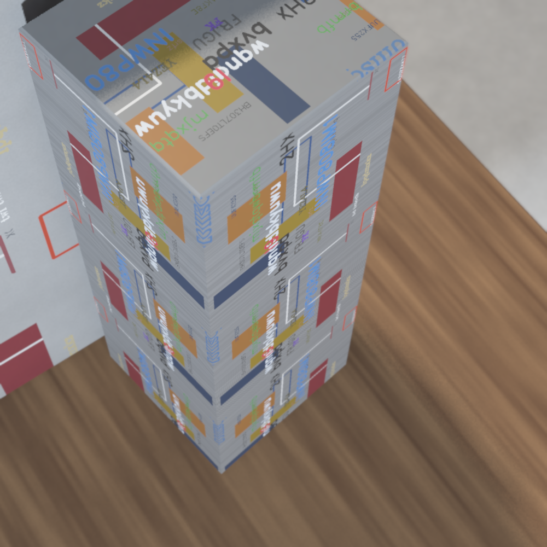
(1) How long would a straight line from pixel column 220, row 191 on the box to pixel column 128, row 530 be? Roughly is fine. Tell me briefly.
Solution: I'd say 0.21 meters.
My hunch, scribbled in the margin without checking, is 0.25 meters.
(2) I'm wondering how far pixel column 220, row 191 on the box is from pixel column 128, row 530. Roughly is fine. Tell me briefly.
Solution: Just about 0.21 meters.
